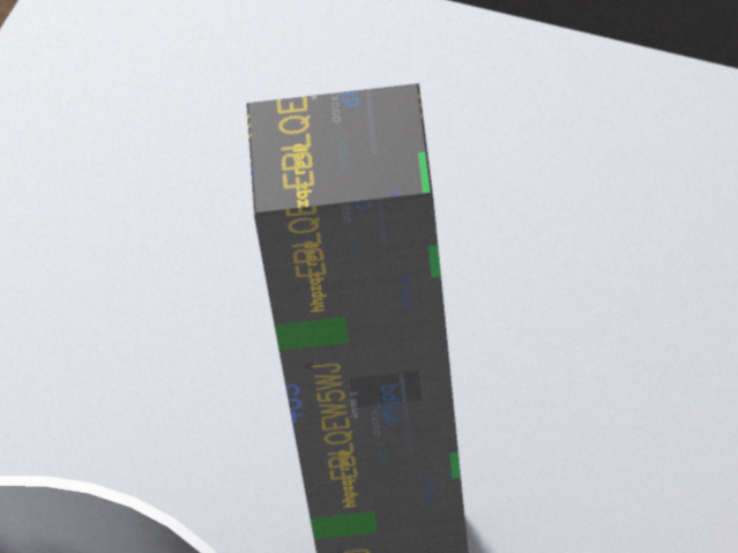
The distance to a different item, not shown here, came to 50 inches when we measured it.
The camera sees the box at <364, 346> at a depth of 26.6 inches.
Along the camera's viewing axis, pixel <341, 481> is 28.5 inches out.
